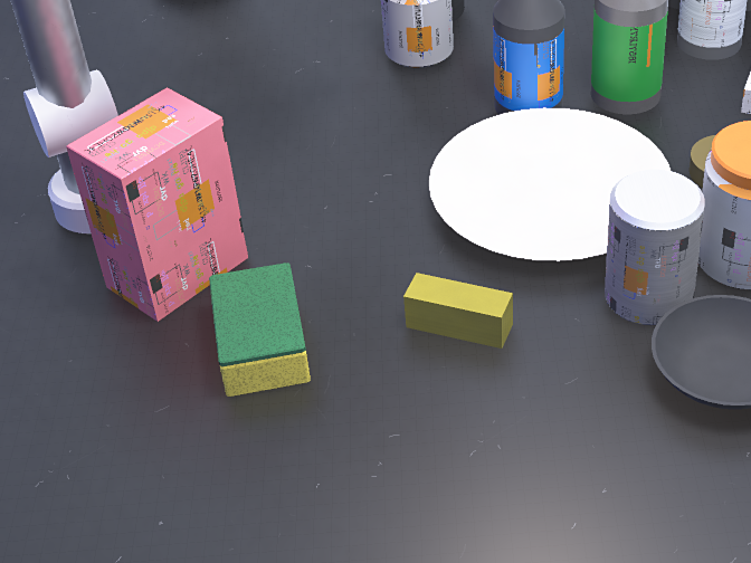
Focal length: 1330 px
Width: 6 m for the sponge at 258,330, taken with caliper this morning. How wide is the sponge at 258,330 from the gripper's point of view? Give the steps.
6 m can't be right, so I'll go by the picture.
Distance ~ 103.0 cm
Opposite edges: (215, 336), (299, 322)
Size in pixels = sqrt((299 - 215)**2 + (336 - 322)**2) = 85 px
Physical size = distance * size in pixels / focal length = 103.0 * 85 / 1330 = 6.6 cm
